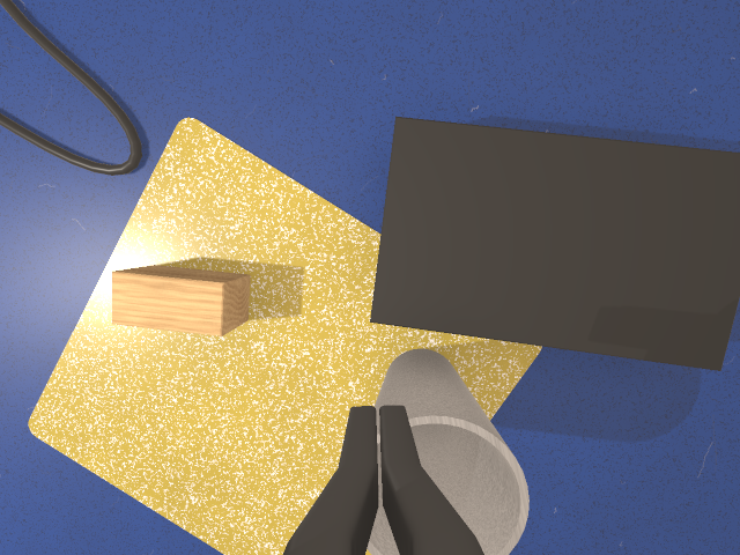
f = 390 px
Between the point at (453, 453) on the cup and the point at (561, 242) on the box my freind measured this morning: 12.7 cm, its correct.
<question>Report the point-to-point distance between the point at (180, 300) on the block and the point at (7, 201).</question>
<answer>16.4 cm</answer>
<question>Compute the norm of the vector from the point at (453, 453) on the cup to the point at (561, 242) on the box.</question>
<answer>12.7 cm</answer>
